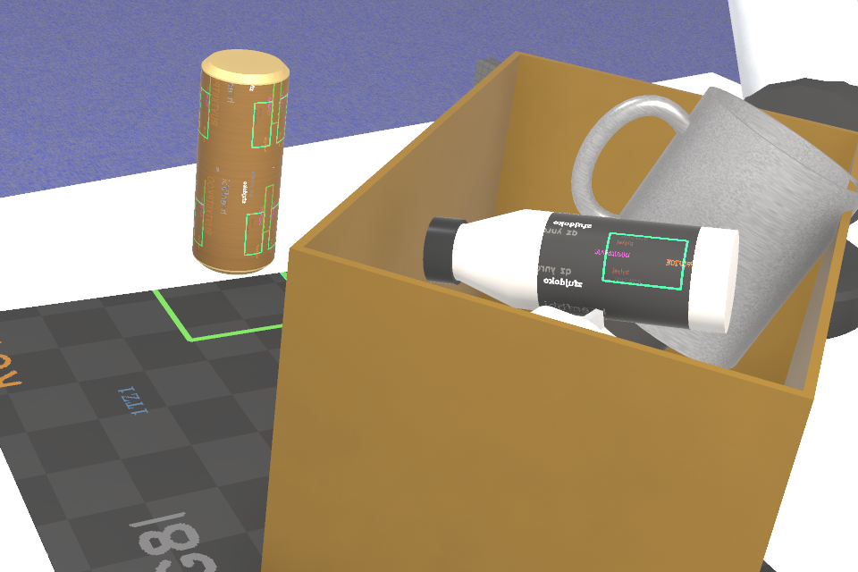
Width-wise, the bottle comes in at 4 cm.
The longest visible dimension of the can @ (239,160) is 14 cm.
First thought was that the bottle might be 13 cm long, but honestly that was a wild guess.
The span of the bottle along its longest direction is 14 cm.
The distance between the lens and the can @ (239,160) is 80 cm.
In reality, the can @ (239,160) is 5 cm wide.
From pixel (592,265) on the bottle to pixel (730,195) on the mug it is 9 cm.
